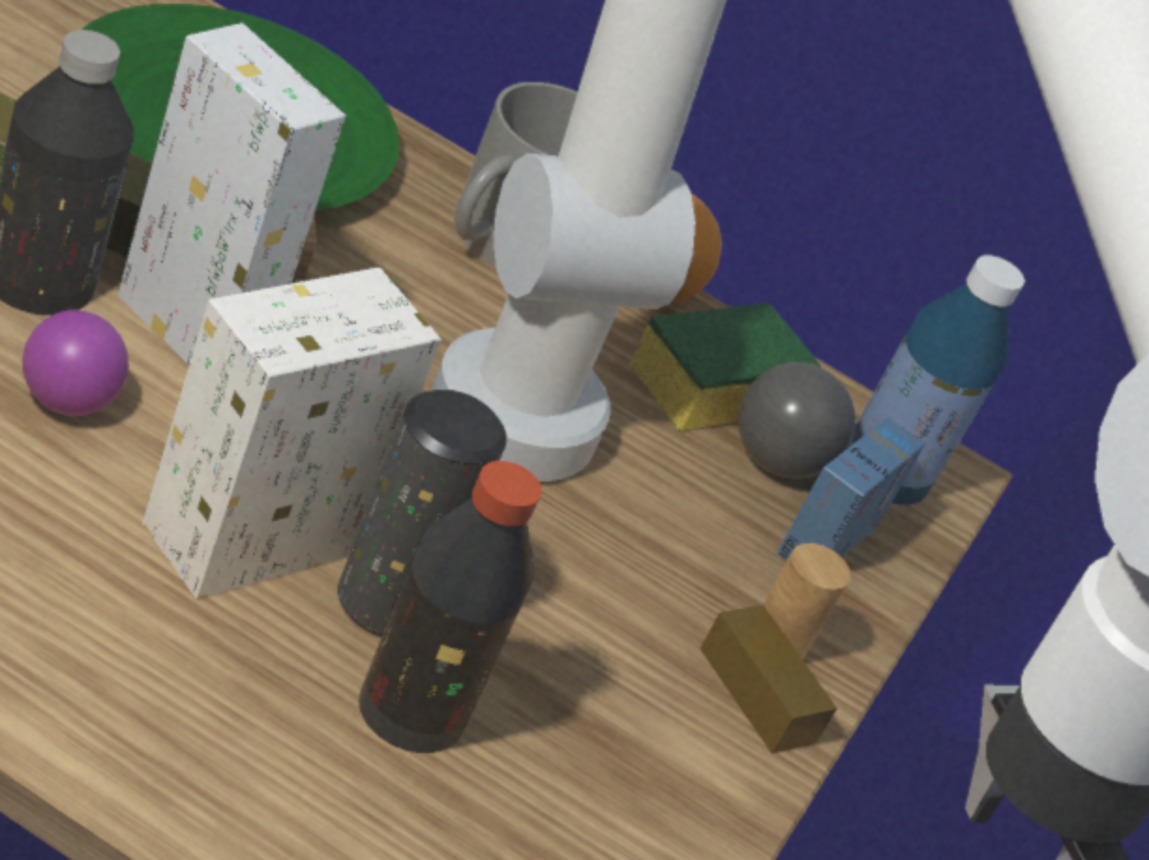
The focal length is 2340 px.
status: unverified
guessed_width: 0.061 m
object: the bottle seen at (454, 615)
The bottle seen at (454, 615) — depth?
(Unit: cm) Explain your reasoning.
Real size ≈ 5.5 cm
Opposite edges: (403, 582), (510, 628)
Size in pixels = sqrt((510 - 403)^2 + (628 - 582)^2) = 116 px
Distance from the camera = focal length * real size / size in pixels = 2340 * 5.5 / 116 = 110.9 cm
